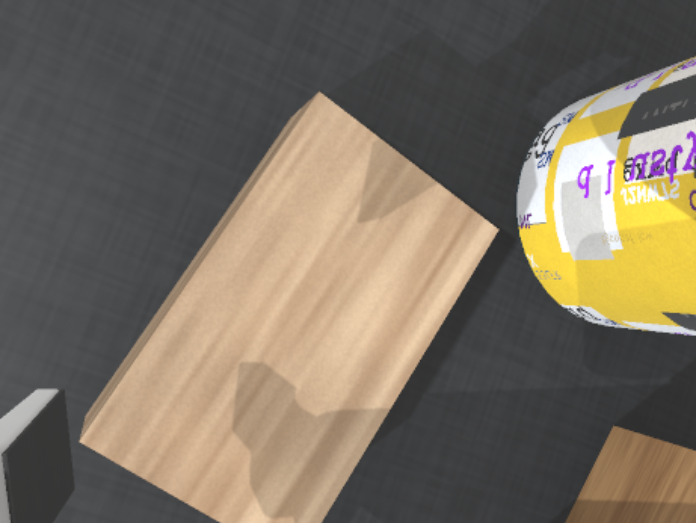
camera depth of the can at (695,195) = 16cm
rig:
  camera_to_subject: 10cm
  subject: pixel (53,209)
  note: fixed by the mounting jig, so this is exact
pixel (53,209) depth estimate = 10cm
